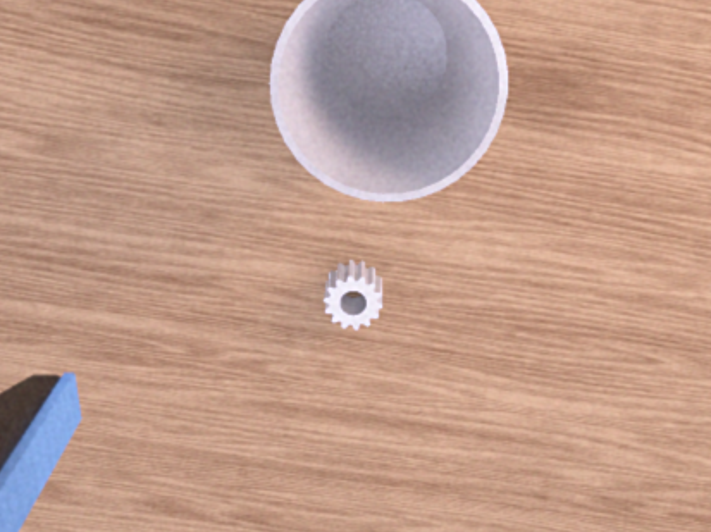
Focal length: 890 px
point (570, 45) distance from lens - 14.9 inches.
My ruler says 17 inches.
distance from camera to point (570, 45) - 17 inches.
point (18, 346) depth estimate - 19.7 inches.
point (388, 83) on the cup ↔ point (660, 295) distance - 7.5 inches.
